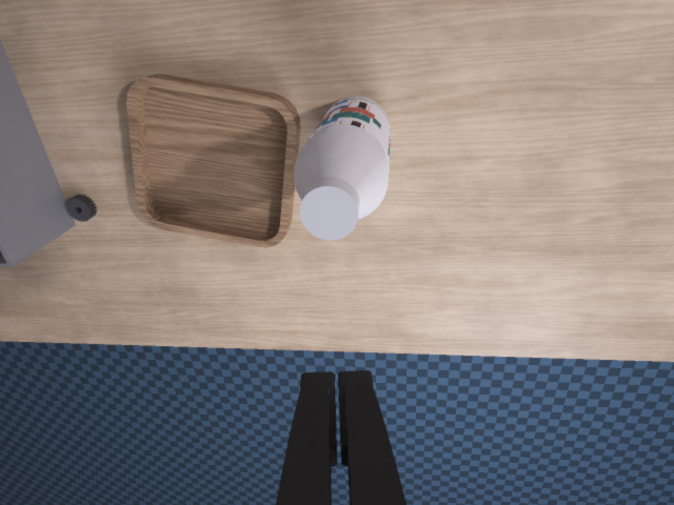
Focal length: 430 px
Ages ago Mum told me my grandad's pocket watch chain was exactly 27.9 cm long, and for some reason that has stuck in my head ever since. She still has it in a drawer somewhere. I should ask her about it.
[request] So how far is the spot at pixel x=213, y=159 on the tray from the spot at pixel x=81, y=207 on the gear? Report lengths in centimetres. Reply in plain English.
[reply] Approximately 15 cm.
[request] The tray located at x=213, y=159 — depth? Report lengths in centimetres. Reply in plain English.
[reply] That's 39.5 cm.
